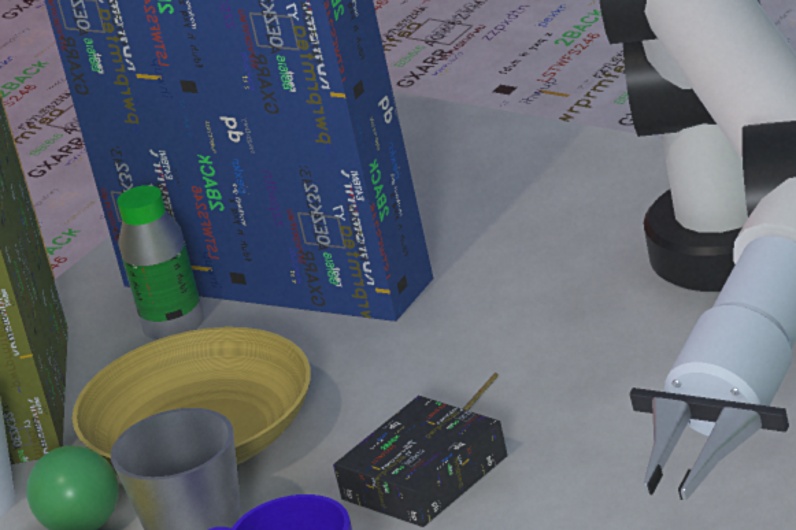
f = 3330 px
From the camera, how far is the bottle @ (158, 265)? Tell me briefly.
Estimated at 7.3 feet.
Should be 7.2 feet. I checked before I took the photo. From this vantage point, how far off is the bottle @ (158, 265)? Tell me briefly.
The depth is 7.2 feet.
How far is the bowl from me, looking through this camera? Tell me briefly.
7.1 feet from the camera.
